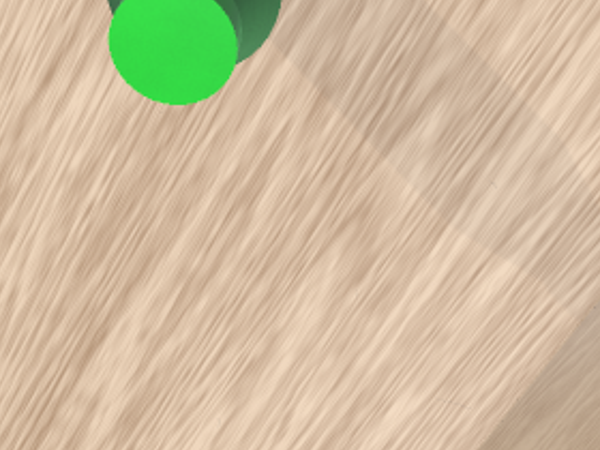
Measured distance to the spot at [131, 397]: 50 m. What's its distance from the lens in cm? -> It looks closer to 50.2 cm, so I'd double-check that 50 m.
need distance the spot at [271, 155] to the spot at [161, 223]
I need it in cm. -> 5.2 cm
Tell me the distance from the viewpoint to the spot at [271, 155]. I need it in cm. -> 44.5 cm
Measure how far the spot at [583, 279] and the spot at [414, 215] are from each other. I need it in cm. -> 7.5 cm
